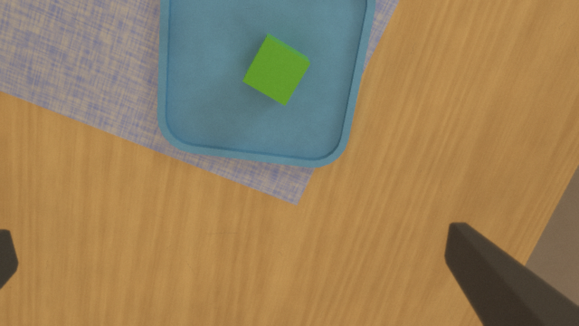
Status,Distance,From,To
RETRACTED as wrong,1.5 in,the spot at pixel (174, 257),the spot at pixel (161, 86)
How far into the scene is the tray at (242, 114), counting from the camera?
roughly 14.9 in

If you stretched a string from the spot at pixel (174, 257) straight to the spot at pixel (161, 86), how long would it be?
roughly 7.1 in

